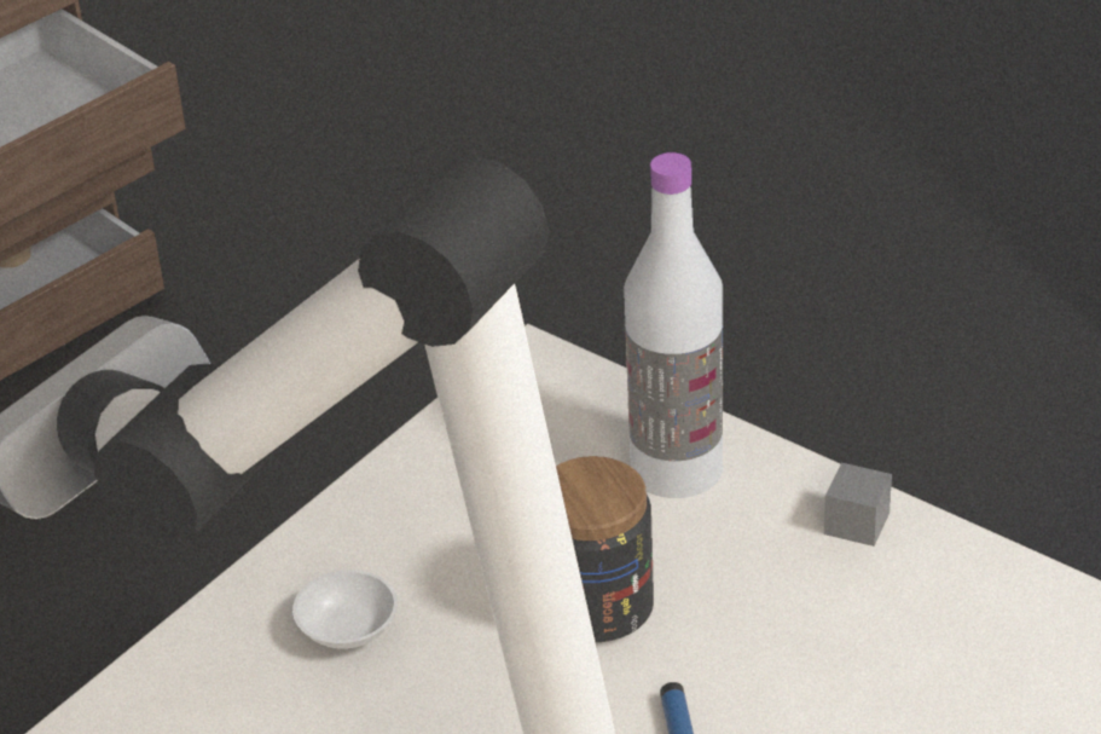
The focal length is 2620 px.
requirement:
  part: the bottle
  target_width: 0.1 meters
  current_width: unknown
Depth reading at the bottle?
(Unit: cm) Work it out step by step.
Actual span ≈ 7.5 cm
Opposite edges: (625, 325), (722, 325)
Apparent span = 722 − 625 = 97 px
Distance = focal length × actual span ÷ apparent span = 2620 × 7.5 ÷ 97 = 202.6 cm
